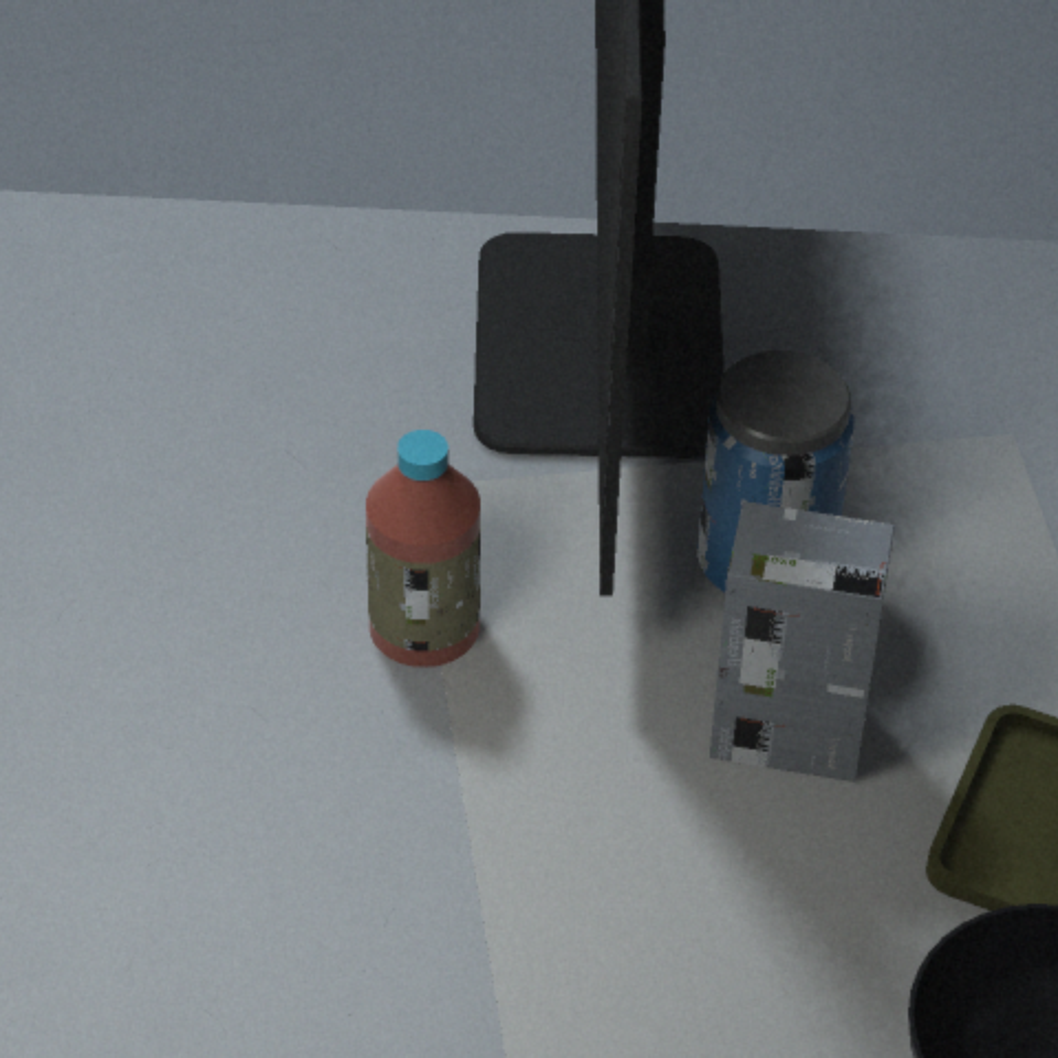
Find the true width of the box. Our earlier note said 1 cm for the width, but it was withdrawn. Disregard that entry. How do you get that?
Depth ≈ 169.0 cm
Edges: (723, 629), (873, 653)
Size in pixels = sqrt((873 - 723)^2 + (653 - 629)^2) = 152 px
Focal length ≈ 2940 px
Actual size = depth * size in pixels / focal length = 169.0 * 152 / 2940 = 8.7 cm
